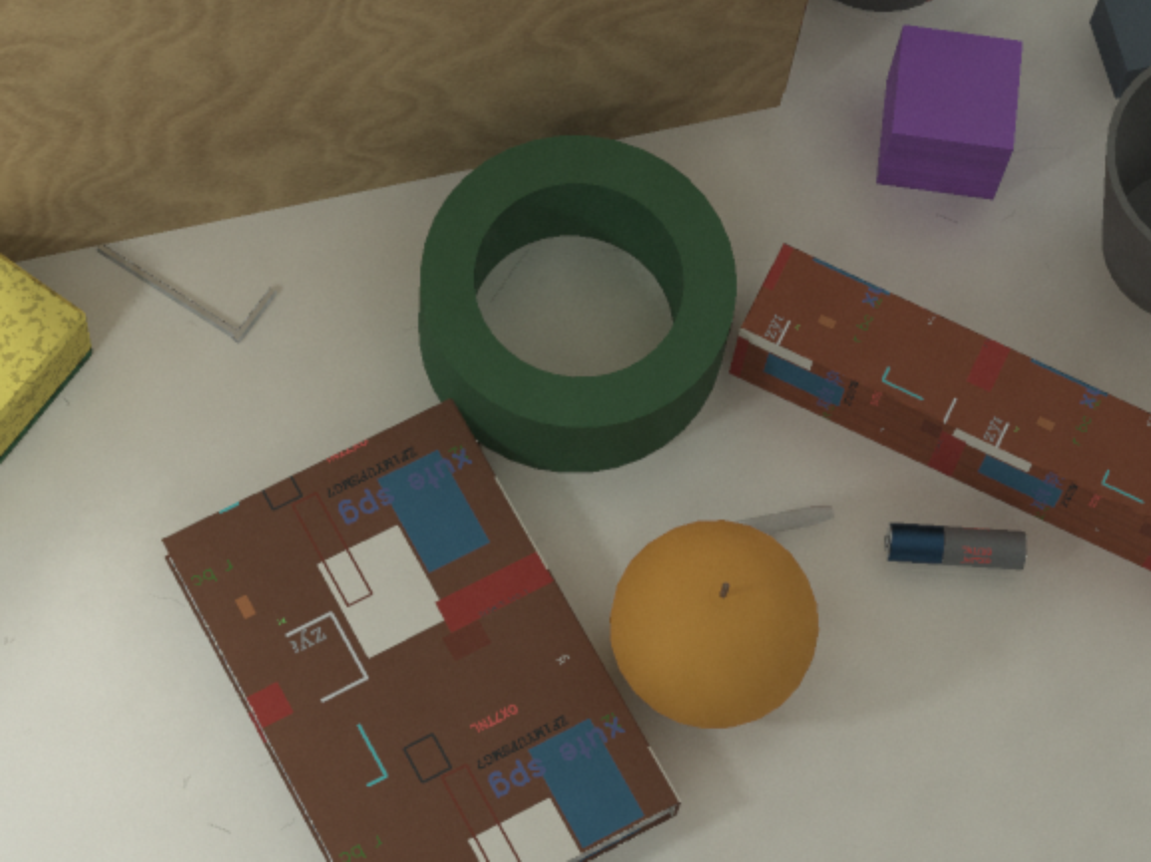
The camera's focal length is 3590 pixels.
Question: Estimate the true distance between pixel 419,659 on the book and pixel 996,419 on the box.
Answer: Just about 0.22 meters.

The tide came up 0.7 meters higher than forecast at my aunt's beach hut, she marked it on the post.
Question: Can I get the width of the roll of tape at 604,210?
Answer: About 0.11 meters.

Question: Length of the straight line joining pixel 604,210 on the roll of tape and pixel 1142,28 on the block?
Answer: My estimate is 0.22 meters.

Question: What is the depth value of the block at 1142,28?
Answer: 1.37 meters or so.

